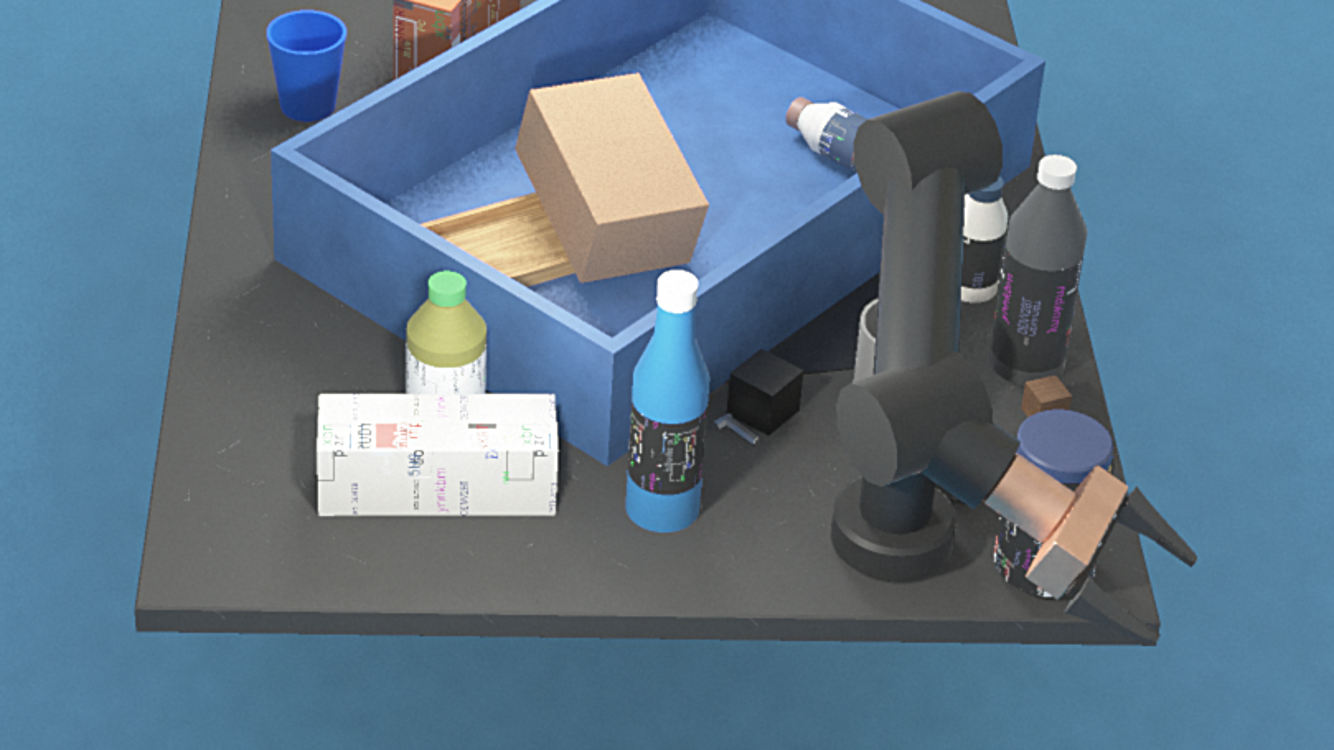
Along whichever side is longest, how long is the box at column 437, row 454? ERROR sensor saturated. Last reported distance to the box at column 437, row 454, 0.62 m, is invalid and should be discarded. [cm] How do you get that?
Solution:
Distance ≈ 238.7 cm
Edge pixels: (317, 454), (556, 454)
Size in the image = 556 - 317 = 239 px
Focal length ≈ 3010 px
True size = distance * size in the image / focal length = 238.7 * 239 / 3010 = 19.0 cm
